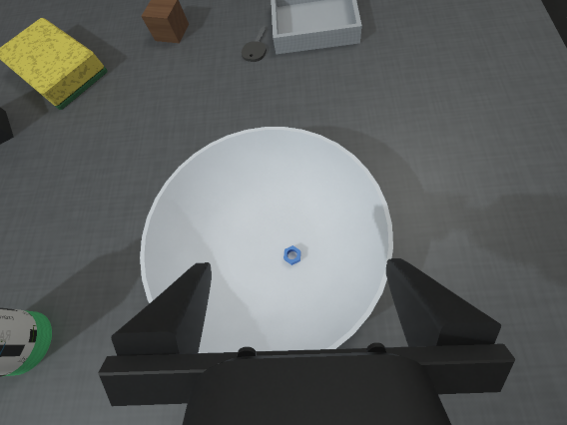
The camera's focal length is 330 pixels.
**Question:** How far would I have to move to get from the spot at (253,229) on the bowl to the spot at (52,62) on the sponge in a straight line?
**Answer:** around 295 millimeters

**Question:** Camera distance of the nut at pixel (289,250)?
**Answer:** around 264 millimeters

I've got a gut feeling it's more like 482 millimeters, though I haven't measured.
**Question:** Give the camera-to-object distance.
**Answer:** around 264 millimeters

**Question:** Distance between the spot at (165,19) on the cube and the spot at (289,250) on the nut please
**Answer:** around 291 millimeters

